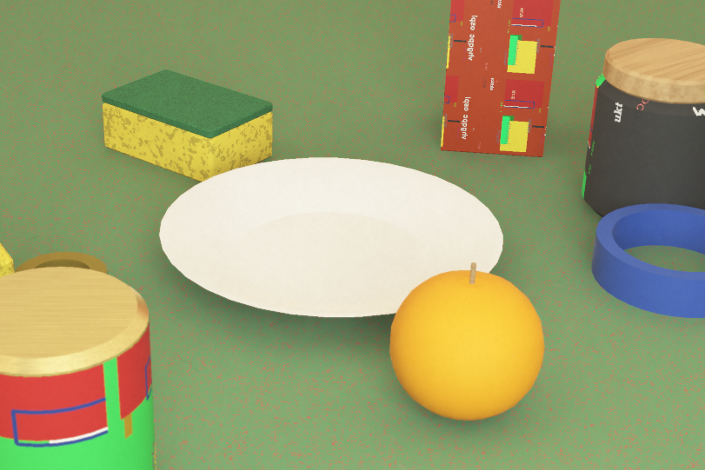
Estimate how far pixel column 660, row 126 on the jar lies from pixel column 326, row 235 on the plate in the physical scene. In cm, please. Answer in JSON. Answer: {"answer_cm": 20.8}
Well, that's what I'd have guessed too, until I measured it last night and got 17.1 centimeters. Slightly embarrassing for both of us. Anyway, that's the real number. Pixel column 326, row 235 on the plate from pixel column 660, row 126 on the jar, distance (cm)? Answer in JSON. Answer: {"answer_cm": 17.1}
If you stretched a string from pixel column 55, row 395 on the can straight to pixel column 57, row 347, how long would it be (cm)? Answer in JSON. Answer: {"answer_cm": 1.4}
